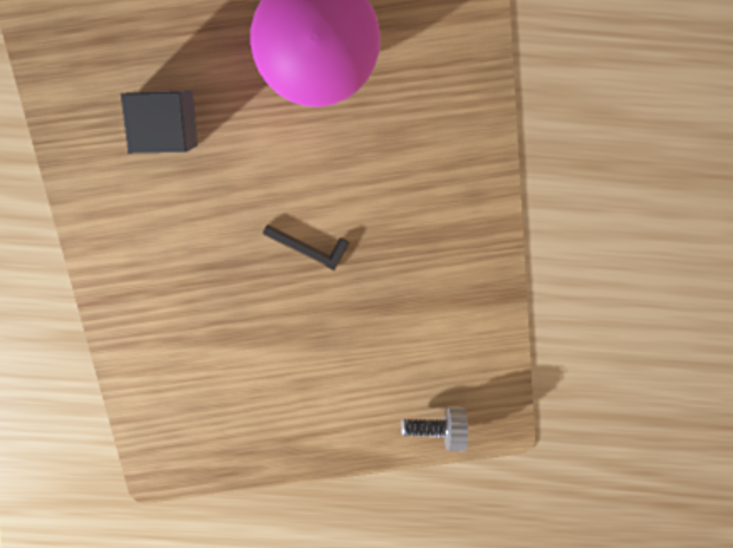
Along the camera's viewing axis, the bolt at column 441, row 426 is 425mm out.
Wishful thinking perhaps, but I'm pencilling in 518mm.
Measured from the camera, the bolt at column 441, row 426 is 425mm away.
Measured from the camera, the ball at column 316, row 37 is 304mm away.
